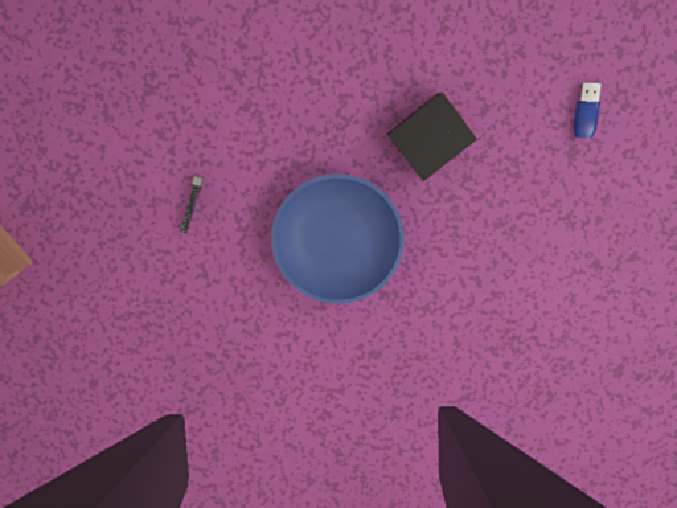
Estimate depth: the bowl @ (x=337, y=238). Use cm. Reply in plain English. Measured from the camera, the bowl @ (x=337, y=238) is 45.1 centimeters away.
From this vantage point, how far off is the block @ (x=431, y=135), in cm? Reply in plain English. The distance between the lens and the block @ (x=431, y=135) is 41.4 centimeters.
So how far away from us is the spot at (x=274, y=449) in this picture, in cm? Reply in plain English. The range from the camera to the spot at (x=274, y=449) is 49.7 centimeters.
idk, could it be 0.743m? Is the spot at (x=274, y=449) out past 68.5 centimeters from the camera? no
